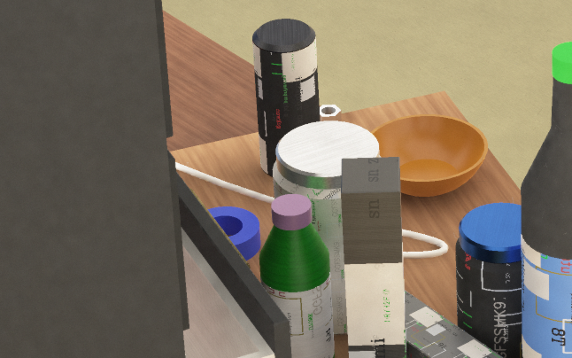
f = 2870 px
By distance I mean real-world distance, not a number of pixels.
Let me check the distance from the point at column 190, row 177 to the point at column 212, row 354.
Looks like 0.3 m.
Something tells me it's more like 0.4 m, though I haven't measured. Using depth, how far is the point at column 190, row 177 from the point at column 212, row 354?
roughly 0.3 m
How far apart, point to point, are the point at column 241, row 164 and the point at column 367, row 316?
Just about 0.4 m.
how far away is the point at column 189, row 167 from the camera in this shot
The camera is 2.5 m from the point at column 189, row 167.
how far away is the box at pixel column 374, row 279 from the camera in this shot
Roughly 2.1 m.
